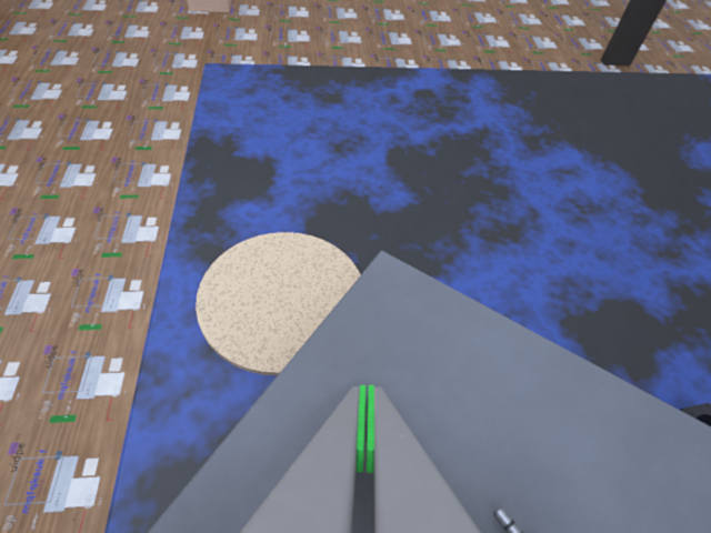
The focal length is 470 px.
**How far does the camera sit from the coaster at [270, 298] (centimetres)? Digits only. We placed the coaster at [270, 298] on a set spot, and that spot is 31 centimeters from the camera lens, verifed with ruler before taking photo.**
31

